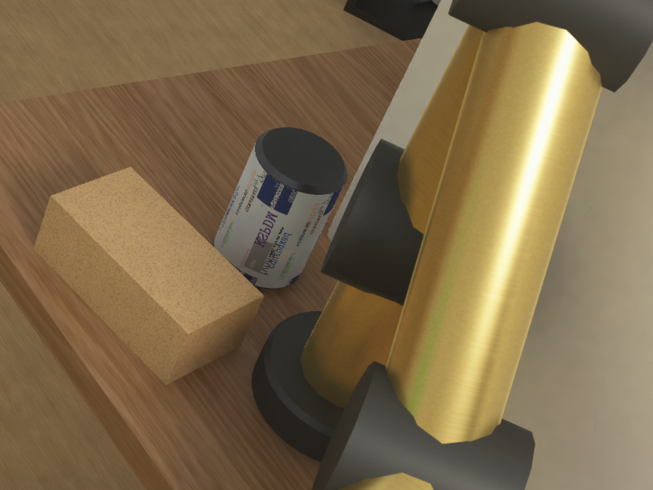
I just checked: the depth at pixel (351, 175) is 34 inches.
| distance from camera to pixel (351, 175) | 34 inches |
